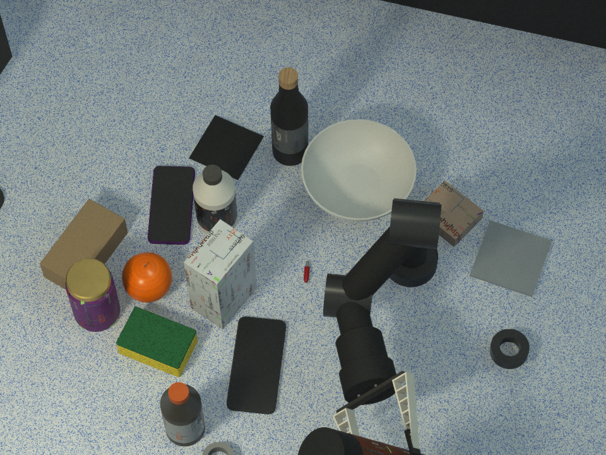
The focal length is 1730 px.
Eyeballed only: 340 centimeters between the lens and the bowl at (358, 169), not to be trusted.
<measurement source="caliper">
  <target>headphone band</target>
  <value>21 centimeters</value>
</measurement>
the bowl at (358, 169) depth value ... 285 centimeters
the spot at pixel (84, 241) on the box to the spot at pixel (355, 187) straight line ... 45 centimeters
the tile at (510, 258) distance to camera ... 277 centimeters
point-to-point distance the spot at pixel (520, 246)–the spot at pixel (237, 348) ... 48 centimeters
